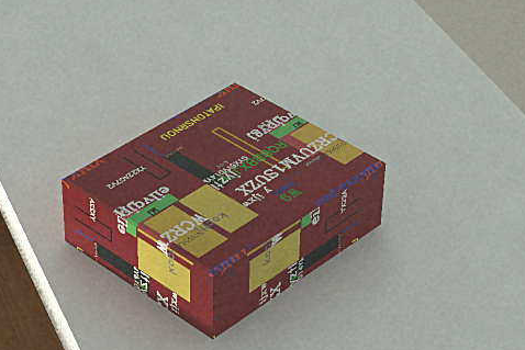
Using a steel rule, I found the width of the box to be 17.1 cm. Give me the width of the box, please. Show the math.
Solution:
Actual span = 17.1 cm, as given
So the width is 17.1 cm.
